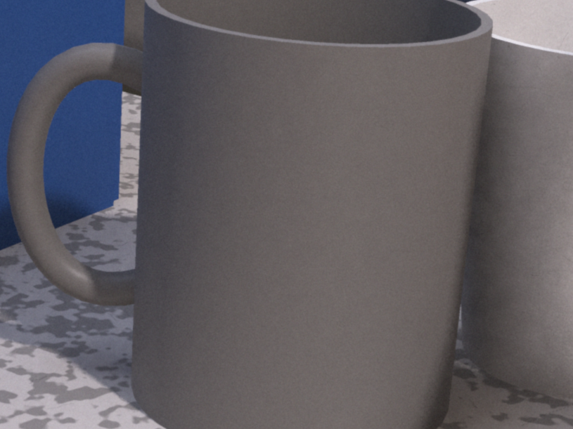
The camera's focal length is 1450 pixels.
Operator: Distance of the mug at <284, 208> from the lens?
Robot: About 351 millimetres
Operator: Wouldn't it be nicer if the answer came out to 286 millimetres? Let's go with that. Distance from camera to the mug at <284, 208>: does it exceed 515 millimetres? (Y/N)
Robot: N
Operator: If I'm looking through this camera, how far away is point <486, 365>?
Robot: About 433 millimetres
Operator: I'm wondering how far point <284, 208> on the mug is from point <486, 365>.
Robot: About 112 millimetres
